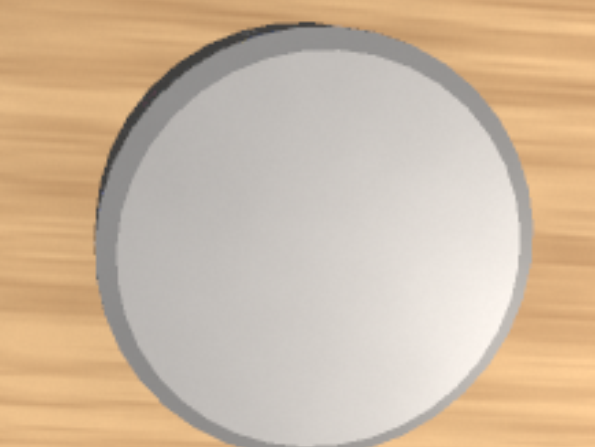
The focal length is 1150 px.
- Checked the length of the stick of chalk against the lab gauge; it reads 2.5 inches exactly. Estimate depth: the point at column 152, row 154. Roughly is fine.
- 8 inches
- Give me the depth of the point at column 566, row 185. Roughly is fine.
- 10 inches
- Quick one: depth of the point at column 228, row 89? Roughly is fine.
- 8 inches
